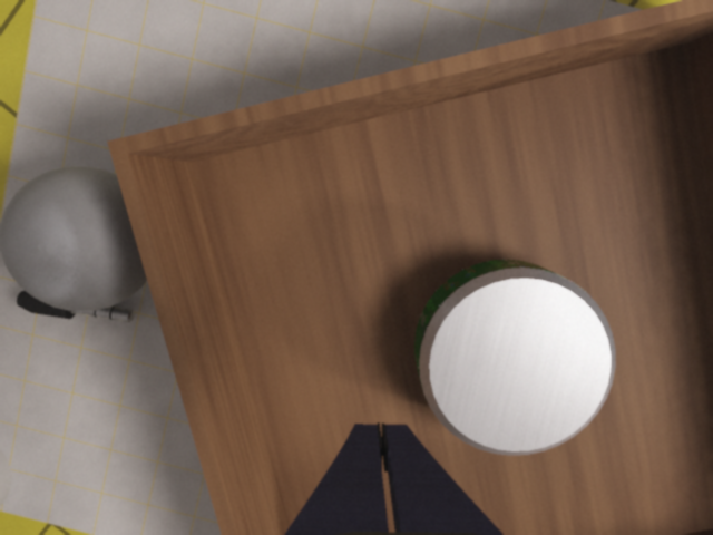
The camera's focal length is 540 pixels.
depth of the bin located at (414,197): 0.257m
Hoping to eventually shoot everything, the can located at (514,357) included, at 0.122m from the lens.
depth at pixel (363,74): 0.252m
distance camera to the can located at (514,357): 0.231m
